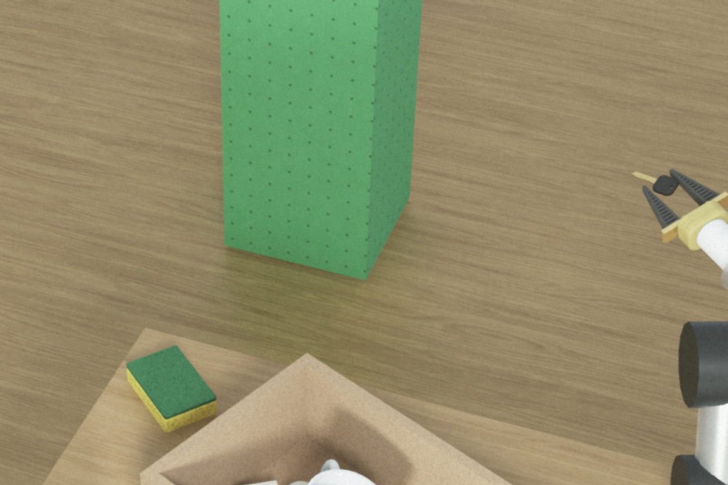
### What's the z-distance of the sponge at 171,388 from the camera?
2.15 meters

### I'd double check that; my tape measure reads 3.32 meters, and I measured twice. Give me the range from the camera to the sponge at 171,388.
3.32 meters

